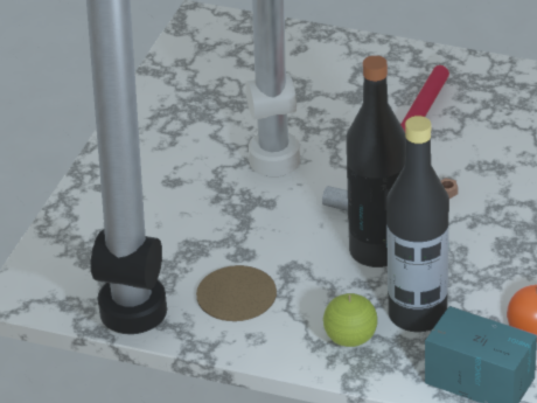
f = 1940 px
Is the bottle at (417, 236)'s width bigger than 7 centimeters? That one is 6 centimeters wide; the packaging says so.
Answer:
No.
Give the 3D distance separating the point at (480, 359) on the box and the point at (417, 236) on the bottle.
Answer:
14 centimeters.
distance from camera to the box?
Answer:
188 centimeters.
